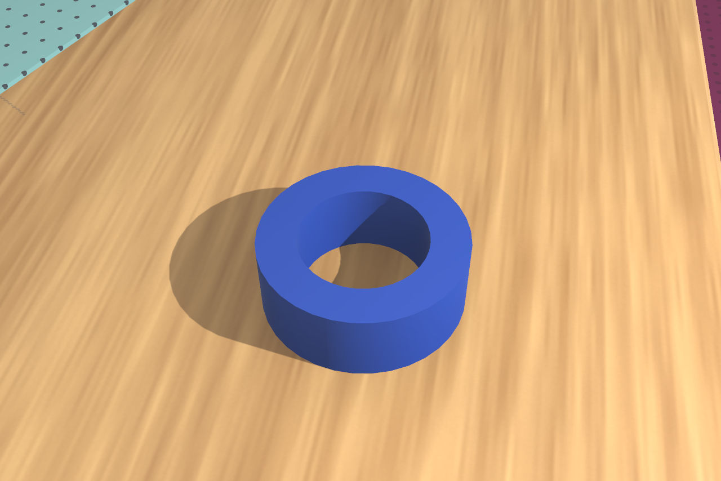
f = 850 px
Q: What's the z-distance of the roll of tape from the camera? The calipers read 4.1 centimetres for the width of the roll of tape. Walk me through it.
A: Physical span ~ 4.1 cm, as given
Edge pixels: (257, 269), (468, 269)
Span in the image = 468 - 257 = 211 px
Distance = focal length * physical span / span in the image = 850 * 4.1 / 211 = 16.5 cm
